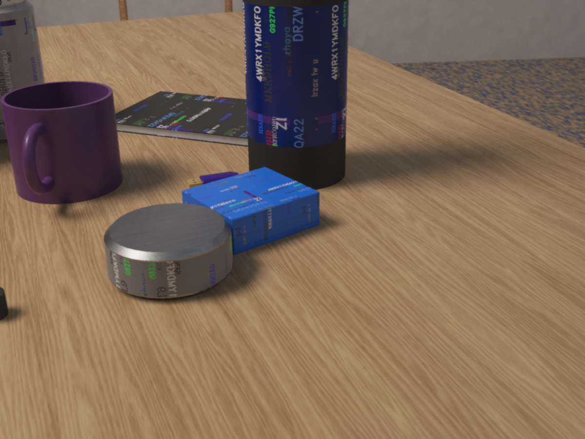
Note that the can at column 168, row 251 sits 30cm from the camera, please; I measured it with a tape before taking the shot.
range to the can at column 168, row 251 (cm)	30
